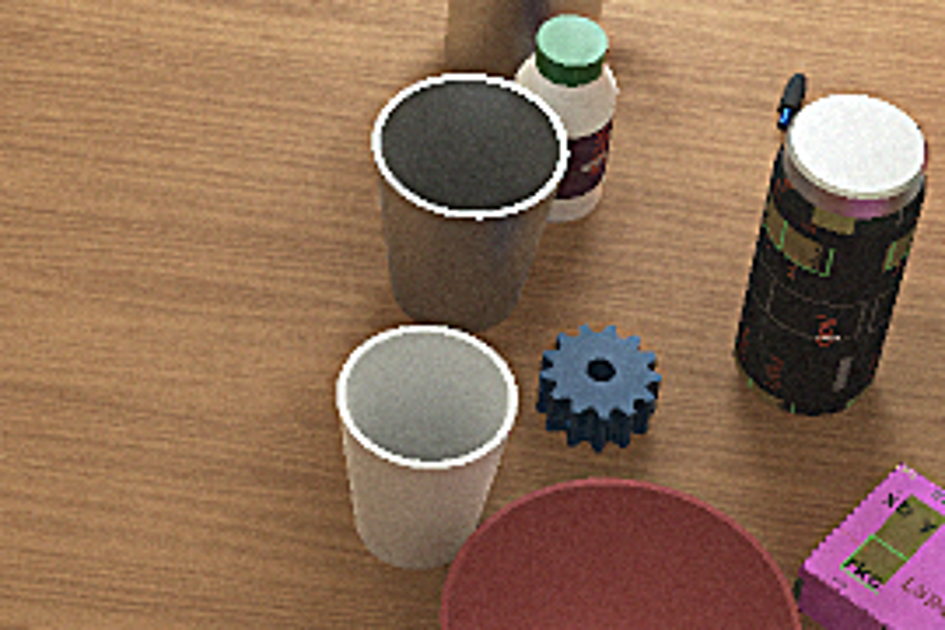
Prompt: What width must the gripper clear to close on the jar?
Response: I'd put it at 0.057 m.

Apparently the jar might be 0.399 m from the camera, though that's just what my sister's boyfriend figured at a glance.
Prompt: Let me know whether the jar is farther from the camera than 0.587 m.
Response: yes

